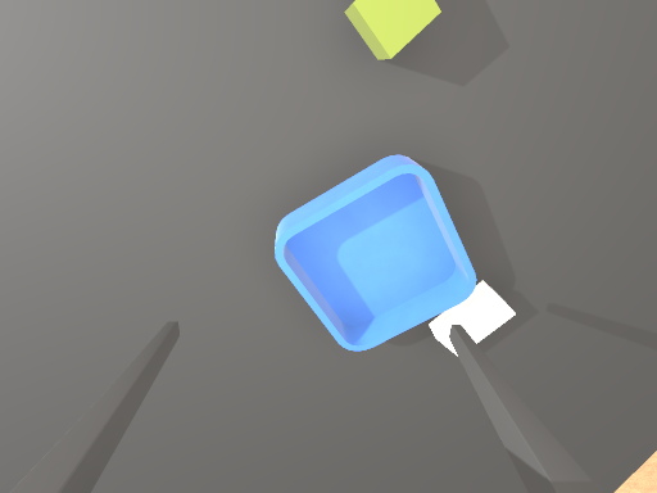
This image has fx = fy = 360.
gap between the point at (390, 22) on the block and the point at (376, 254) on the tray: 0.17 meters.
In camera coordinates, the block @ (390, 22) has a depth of 0.201 meters.
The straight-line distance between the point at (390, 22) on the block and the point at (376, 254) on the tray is 0.17 meters.
